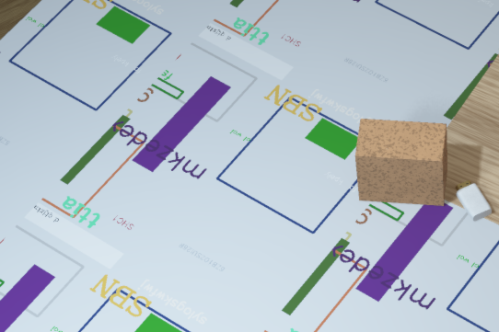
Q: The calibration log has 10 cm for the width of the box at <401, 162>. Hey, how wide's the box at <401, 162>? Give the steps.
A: True span = 10.0 cm (as stated)
Answer: 10.0 cm
